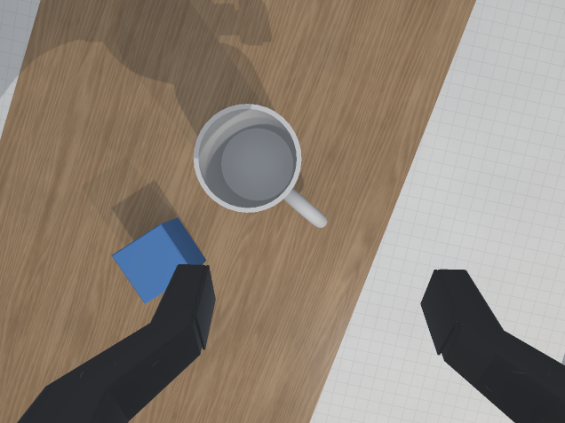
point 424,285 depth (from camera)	31 cm
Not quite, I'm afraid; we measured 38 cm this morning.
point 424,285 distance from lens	38 cm
